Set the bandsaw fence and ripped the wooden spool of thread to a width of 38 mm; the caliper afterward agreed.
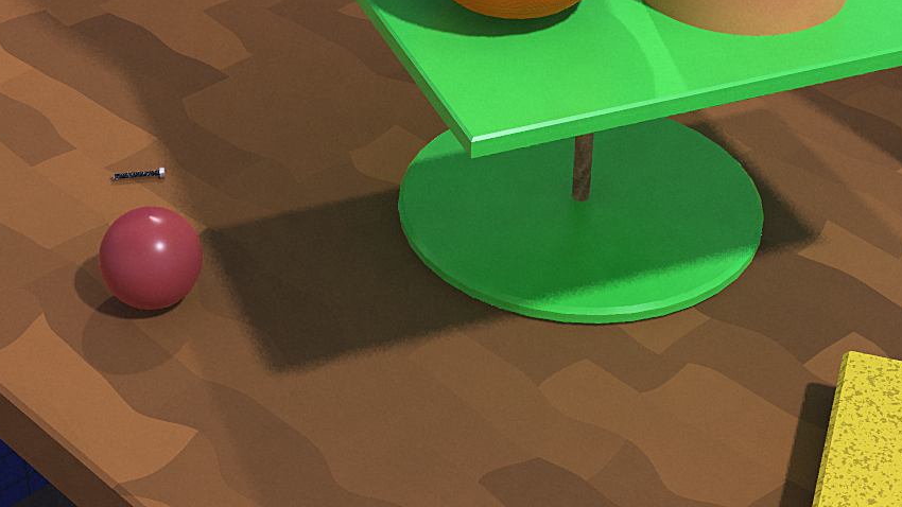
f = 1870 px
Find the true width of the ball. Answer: ~39 mm
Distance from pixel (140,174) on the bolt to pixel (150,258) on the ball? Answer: ~102 mm
